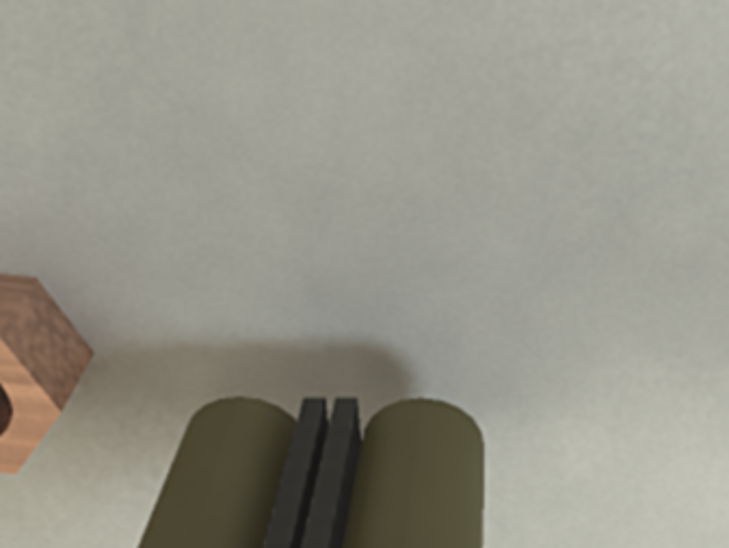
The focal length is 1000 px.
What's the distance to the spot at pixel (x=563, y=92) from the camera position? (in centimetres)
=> The depth is 9.5 centimeters.
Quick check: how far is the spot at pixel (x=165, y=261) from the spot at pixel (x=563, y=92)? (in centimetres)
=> 4.7 centimeters
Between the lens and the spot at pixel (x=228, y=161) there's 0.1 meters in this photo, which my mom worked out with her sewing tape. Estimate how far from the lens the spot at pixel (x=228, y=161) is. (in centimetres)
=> No need to estimate: it's 10 centimeters.
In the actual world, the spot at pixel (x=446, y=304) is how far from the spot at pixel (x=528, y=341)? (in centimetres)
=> Straight line: 1 centimeter.
